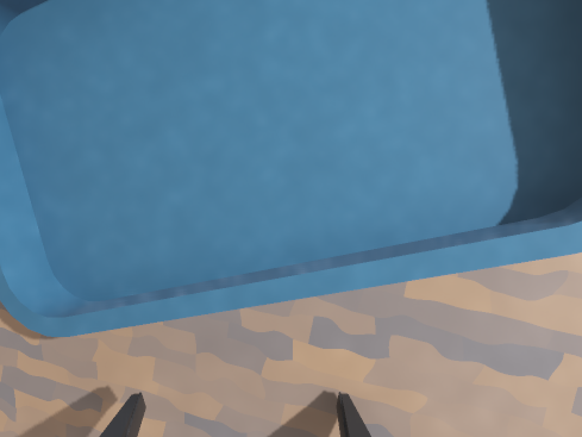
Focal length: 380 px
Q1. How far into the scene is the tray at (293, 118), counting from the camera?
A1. 120 mm

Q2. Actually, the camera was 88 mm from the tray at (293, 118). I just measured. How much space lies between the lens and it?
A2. 88 mm

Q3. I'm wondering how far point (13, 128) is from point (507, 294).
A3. 134 mm

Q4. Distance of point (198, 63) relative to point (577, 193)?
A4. 87 mm

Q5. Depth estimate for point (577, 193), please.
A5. 76 mm

